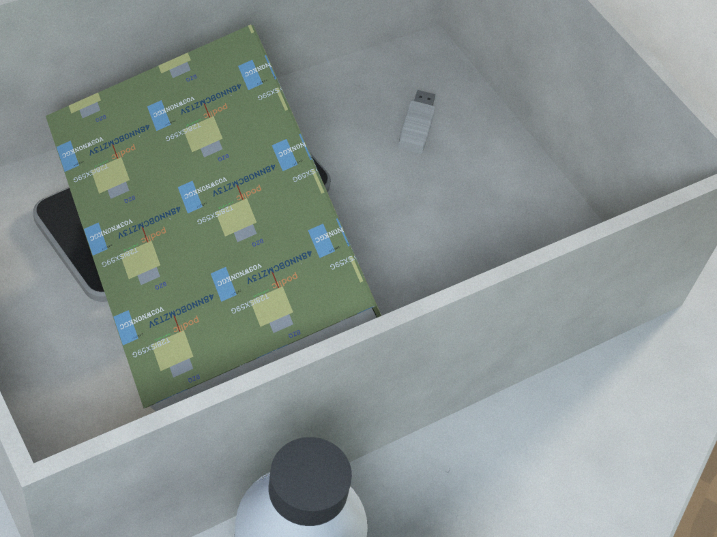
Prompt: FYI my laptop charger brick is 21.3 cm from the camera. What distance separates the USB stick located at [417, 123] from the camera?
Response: About 74.4 cm

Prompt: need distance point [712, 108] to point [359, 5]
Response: About 24.3 cm

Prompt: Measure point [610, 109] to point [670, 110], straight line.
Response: About 5.1 cm

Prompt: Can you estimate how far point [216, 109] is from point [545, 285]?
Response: About 18.7 cm

